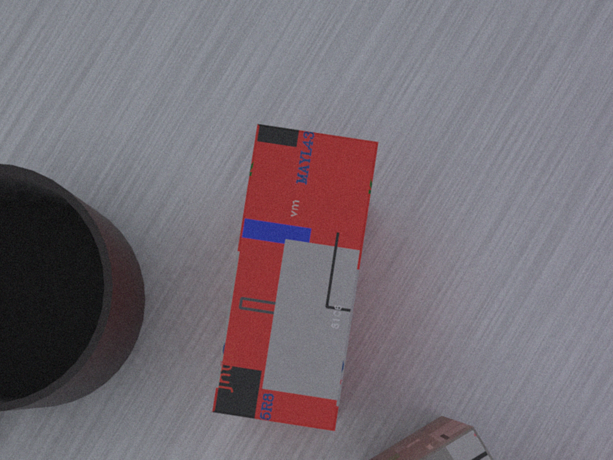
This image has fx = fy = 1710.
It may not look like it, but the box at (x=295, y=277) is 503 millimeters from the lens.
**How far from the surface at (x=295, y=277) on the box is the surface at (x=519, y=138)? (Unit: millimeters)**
199 mm.

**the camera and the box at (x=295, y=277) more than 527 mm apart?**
No.

